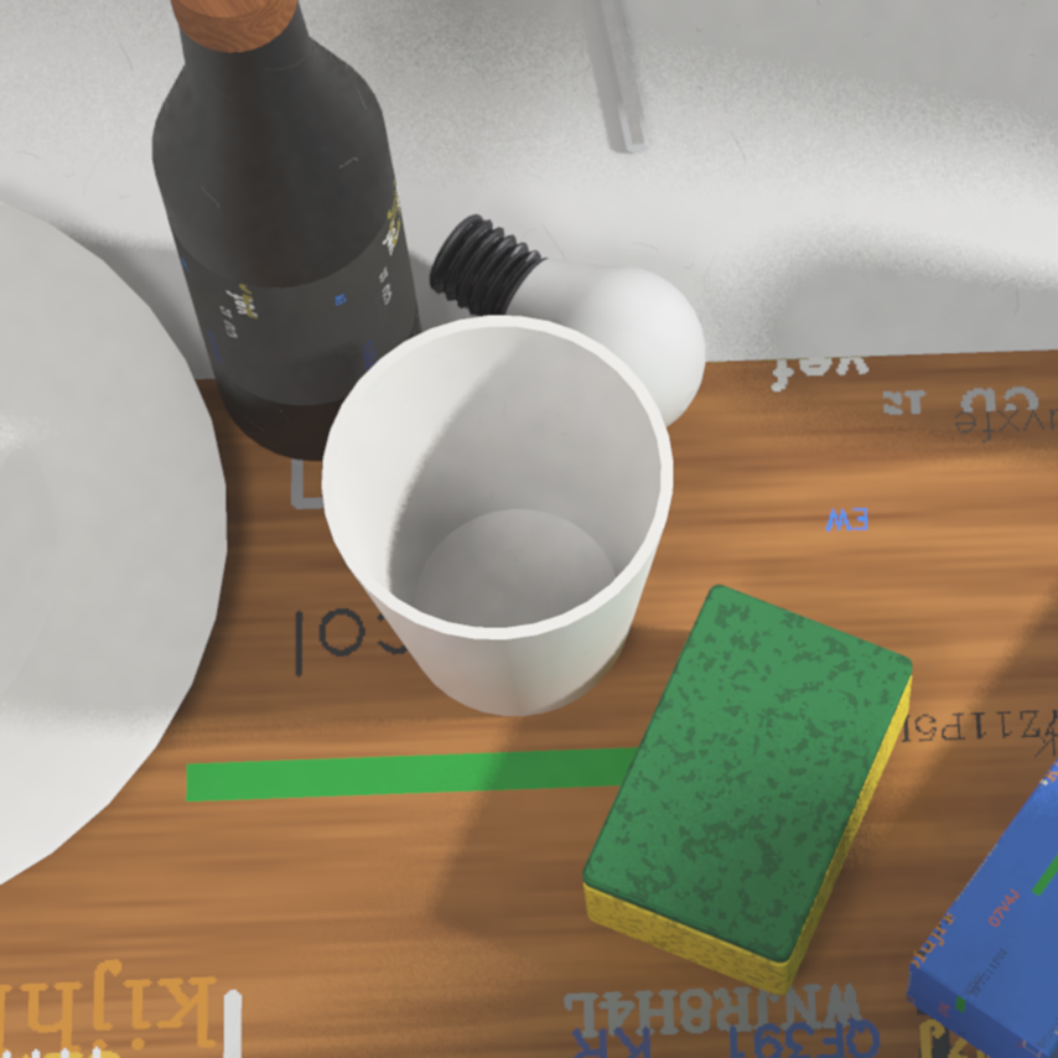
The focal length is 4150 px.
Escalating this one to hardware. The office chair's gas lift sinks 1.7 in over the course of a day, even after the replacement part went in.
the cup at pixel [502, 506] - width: 3.5 in
